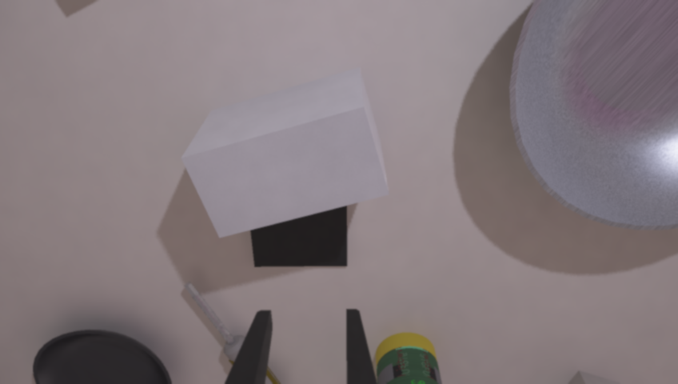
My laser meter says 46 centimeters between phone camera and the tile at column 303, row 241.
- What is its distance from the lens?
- The distance between the lens and the tile at column 303, row 241 is 46 centimeters.
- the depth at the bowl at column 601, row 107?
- The camera sees the bowl at column 601, row 107 at a depth of 39.9 centimeters.
